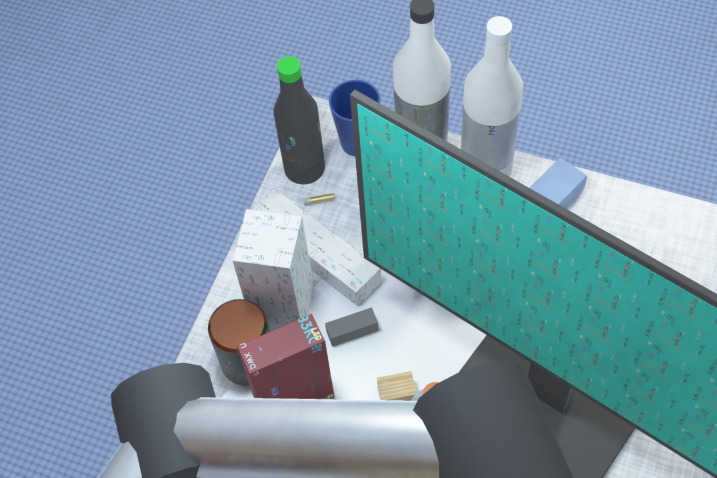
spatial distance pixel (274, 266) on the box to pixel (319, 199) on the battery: 0.271 meters
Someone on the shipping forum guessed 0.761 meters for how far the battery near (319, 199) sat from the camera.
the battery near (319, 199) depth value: 1.562 meters
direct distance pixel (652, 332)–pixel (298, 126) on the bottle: 0.589 meters
